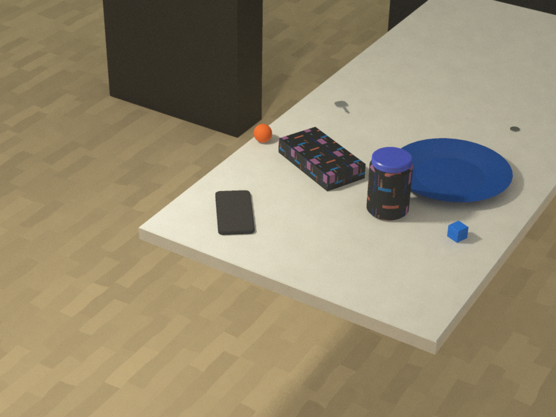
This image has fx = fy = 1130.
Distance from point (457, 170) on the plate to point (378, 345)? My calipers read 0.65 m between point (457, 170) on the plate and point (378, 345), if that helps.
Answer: 0.65 m
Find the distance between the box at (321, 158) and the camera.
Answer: 2.31 m
